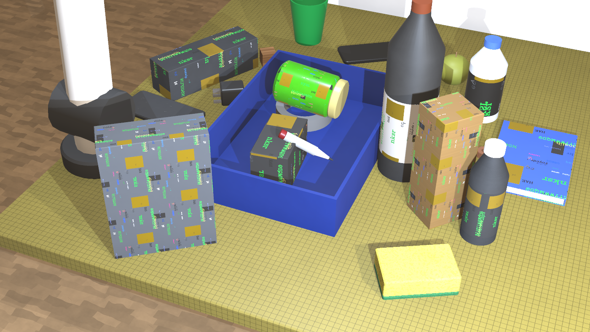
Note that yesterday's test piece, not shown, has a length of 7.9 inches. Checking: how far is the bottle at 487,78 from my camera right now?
Approximately 55.1 inches.

